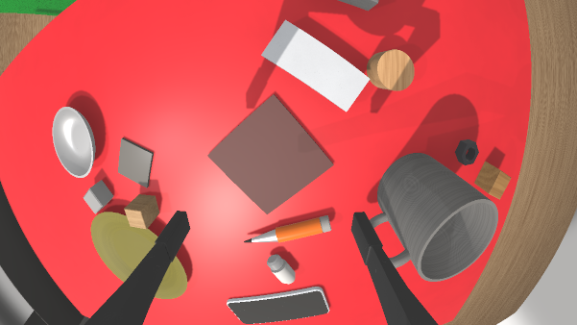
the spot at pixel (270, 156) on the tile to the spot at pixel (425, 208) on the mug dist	6in
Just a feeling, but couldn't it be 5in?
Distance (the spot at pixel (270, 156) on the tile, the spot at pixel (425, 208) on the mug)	6in
